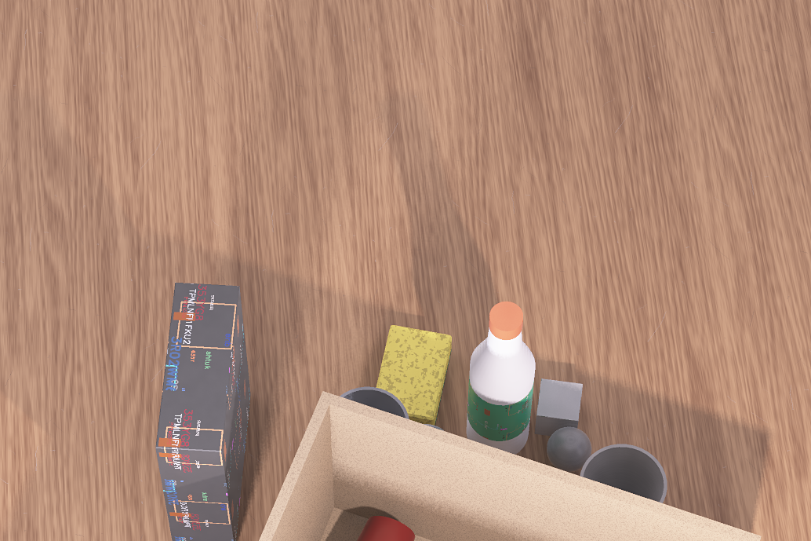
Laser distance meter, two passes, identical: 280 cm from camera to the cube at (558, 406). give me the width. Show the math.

Distance = 280.0 cm (from the question)
Opposite edges: (538, 406), (578, 411)
Size in the image = √((578 − 538)² + (411 − 406)²) = 40 px
Focal length ≈ 2640 px
Actual size = distance × size in the image ÷ focal length = 280.0 × 40 ÷ 2640 = 4.2 cm
